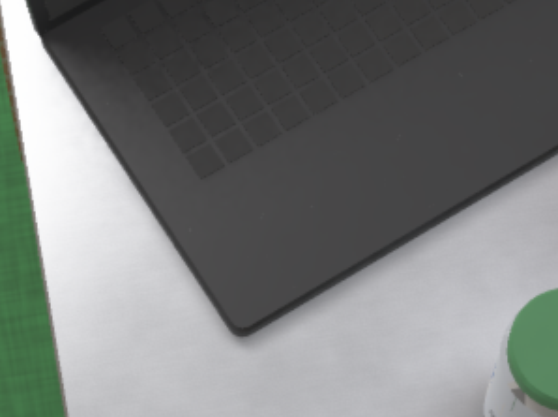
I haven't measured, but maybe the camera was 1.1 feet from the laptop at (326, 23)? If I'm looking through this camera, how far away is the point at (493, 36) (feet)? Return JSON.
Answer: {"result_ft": 5.1}
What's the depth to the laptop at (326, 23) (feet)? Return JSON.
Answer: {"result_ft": 5.1}
